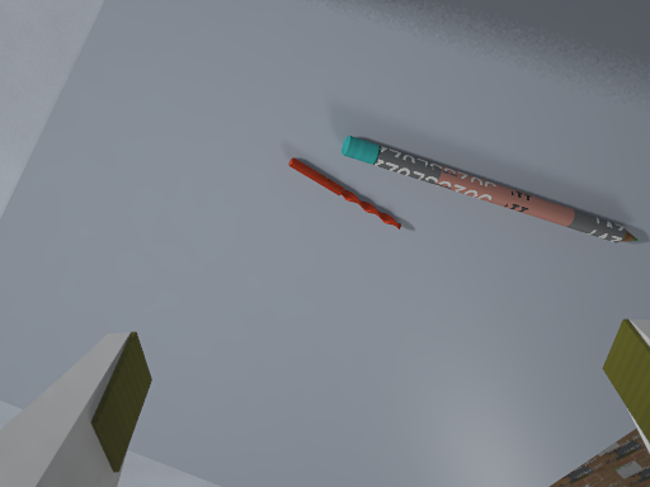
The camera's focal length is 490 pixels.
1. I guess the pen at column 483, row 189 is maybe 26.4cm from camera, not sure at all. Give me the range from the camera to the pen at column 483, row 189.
Around 19.9cm
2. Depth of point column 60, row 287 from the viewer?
Around 22.3cm
